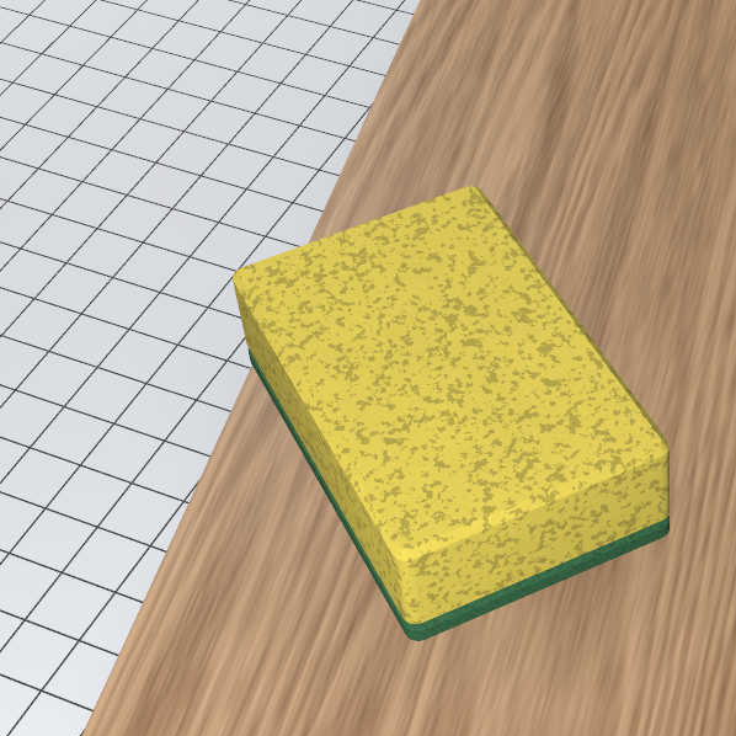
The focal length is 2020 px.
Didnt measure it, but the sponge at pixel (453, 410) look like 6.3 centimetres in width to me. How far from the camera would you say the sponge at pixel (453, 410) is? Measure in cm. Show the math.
Actual span ≈ 7.9 cm
Edges: (318, 478), (583, 327)
Apparent span = √((583 − 318)² + (478 − 327)²) = 305 px
Depth = focal length × actual span ÷ apparent span = 2020 × 7.9 ÷ 305 = 52.3 cm
